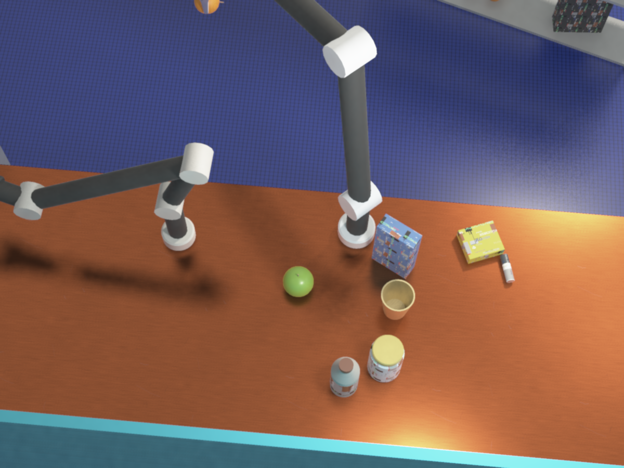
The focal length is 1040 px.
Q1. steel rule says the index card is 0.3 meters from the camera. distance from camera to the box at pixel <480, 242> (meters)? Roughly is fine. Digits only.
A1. 2.4

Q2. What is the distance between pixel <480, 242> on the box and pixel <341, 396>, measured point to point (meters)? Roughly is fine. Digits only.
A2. 0.5

